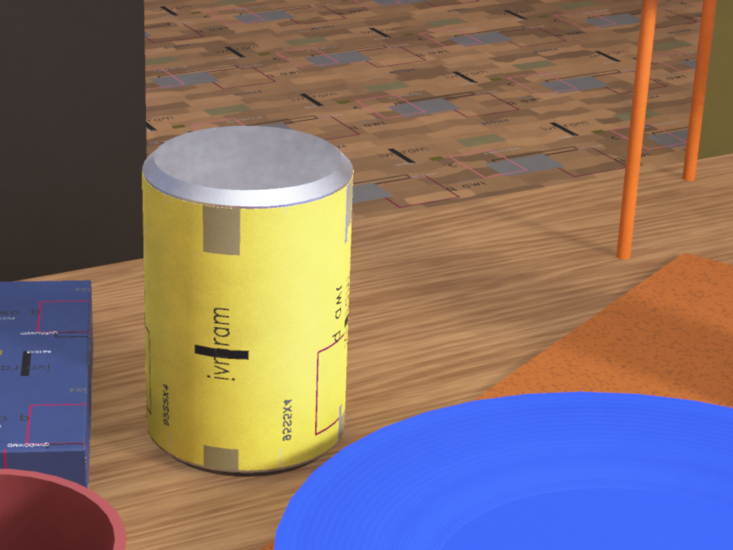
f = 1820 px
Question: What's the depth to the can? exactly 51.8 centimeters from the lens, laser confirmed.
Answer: Based on your figure, 51.8 centimeters.

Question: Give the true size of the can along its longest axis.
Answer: It's 10.6 centimeters long.

